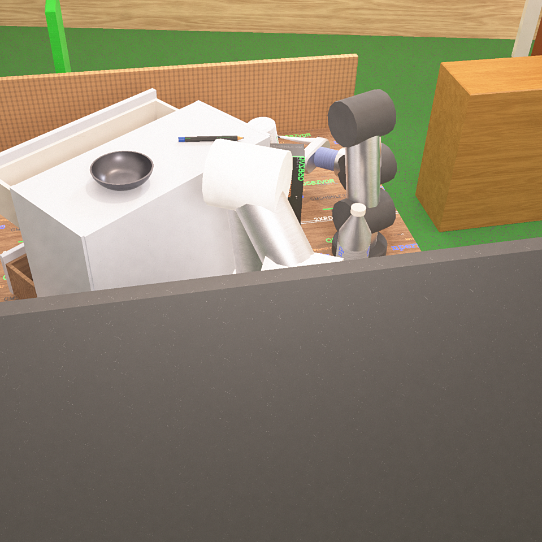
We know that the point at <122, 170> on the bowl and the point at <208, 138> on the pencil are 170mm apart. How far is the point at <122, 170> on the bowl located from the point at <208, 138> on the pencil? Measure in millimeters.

170

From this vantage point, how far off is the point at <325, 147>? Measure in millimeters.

1622

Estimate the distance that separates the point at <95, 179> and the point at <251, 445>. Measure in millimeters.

513

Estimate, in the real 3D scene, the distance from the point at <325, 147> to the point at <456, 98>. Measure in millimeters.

1011

